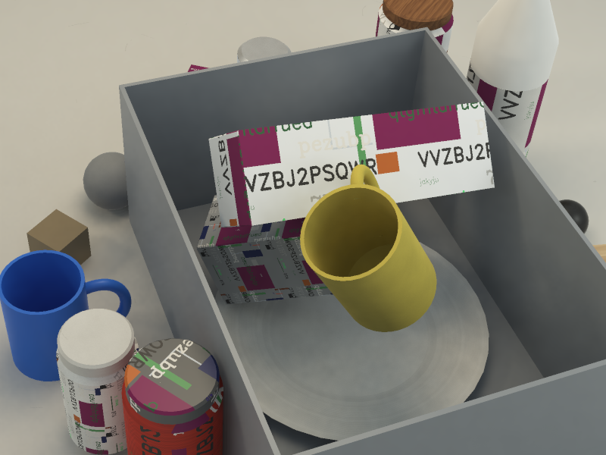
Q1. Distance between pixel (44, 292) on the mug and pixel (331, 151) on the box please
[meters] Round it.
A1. 0.29 meters

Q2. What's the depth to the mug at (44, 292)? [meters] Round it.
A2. 0.95 meters

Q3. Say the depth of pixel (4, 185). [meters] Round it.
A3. 1.09 meters

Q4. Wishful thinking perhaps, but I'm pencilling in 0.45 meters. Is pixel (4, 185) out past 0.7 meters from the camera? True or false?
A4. True

